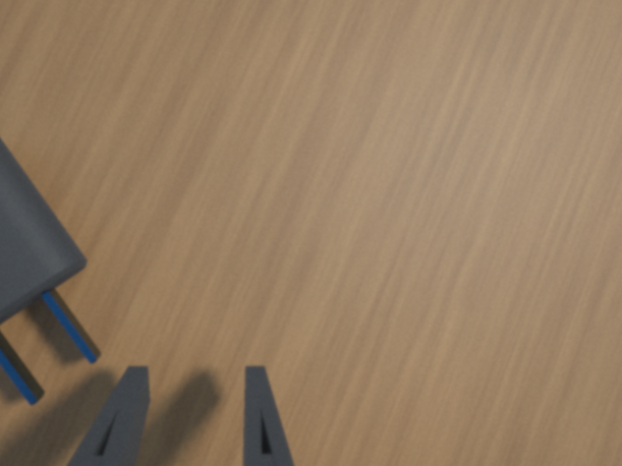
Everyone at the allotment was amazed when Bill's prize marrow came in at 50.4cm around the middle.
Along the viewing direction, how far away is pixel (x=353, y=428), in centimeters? 13cm
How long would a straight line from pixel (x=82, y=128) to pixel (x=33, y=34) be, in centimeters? 2.2cm
